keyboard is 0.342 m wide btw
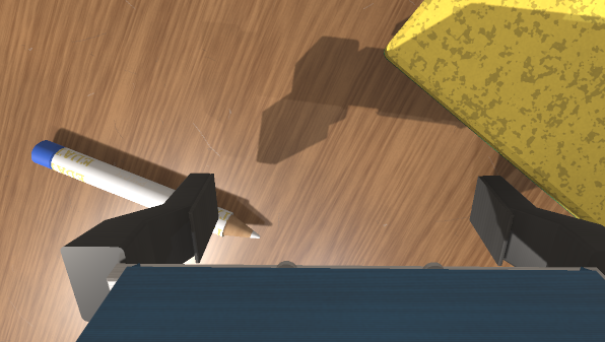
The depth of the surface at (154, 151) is 0.166 m.
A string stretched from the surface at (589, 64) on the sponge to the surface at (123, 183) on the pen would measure 0.171 m.
